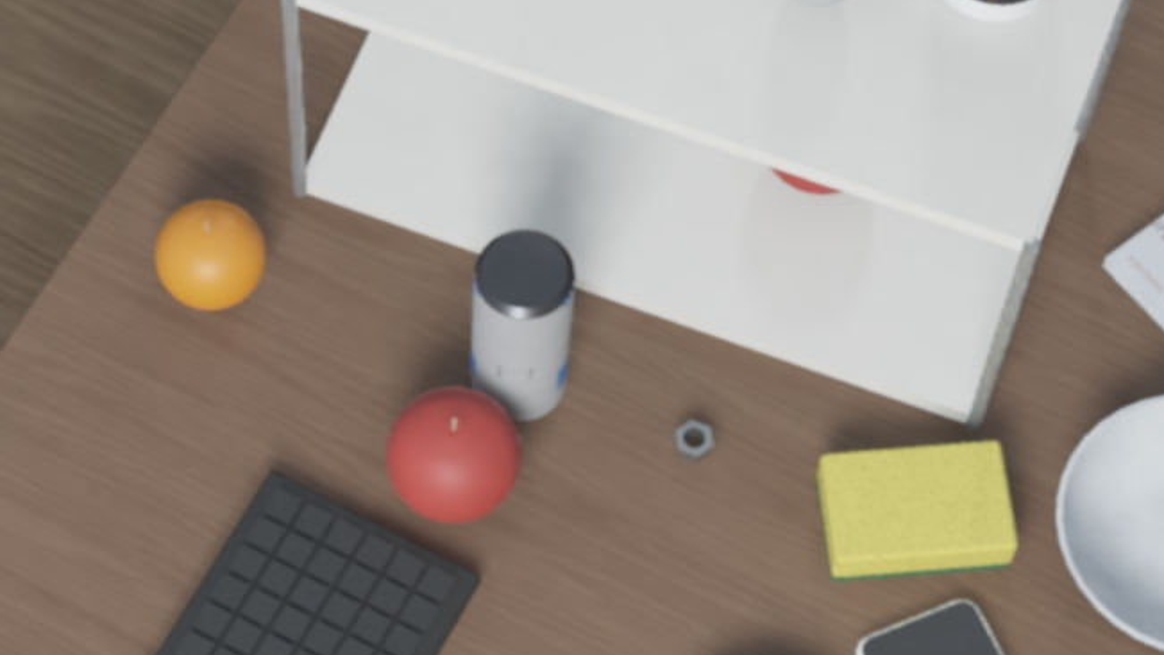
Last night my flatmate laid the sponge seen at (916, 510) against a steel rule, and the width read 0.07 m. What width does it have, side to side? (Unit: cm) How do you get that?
Real span = 7.0 cm (from the question)
So the width is 7.0 cm.
